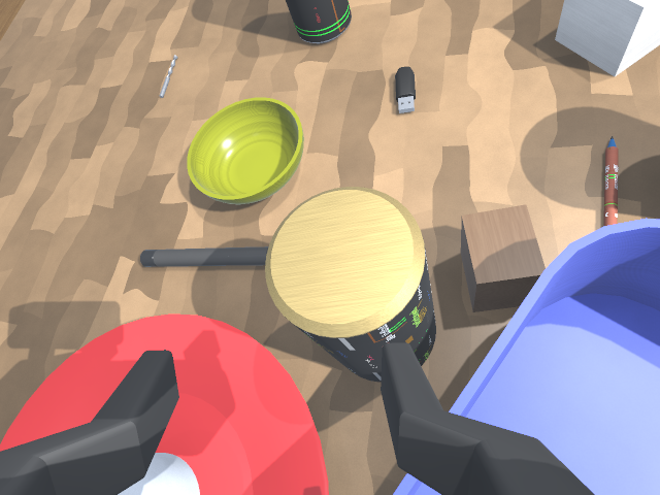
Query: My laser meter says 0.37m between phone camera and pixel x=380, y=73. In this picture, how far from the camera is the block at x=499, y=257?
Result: The depth is 0.227m.
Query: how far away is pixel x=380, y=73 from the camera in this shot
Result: 0.37m from the camera.
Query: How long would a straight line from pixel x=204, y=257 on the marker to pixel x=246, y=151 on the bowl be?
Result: It comes to 0.101m.
